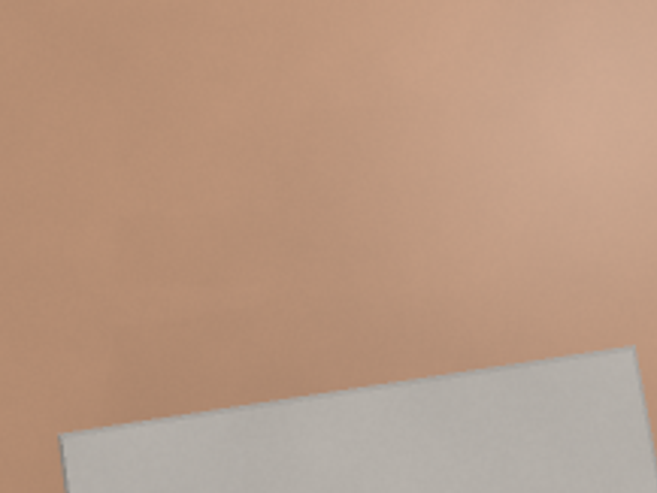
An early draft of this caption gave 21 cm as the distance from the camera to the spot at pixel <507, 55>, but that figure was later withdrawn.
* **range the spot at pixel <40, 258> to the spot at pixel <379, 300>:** 6 cm.
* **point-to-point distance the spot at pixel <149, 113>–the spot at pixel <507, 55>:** 6 cm.
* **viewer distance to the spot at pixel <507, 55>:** 19 cm.
